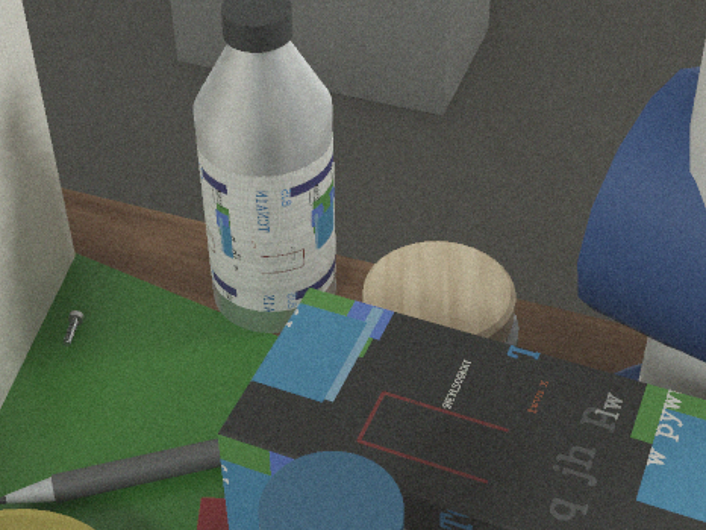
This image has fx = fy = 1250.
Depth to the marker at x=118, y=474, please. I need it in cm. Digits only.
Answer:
53.8
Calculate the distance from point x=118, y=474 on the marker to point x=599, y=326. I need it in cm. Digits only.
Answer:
24.4
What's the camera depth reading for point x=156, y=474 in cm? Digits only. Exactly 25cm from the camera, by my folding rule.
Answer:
25
